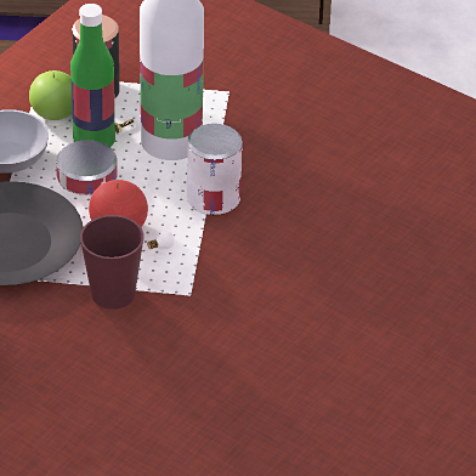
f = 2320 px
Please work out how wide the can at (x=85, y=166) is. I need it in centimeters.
8 centimetres
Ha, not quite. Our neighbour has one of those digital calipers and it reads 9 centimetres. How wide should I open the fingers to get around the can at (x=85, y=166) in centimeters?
9 centimetres
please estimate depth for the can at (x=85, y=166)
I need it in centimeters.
344 centimetres
